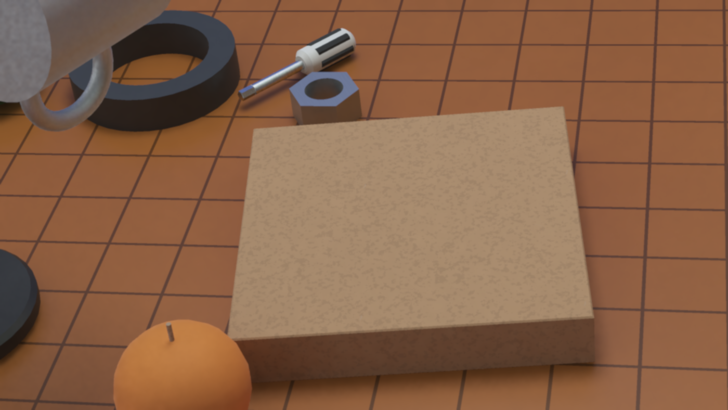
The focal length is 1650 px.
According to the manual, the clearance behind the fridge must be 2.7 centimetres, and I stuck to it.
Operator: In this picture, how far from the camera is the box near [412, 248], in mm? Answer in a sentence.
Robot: The camera is separated from the box near [412, 248] by 870 mm.
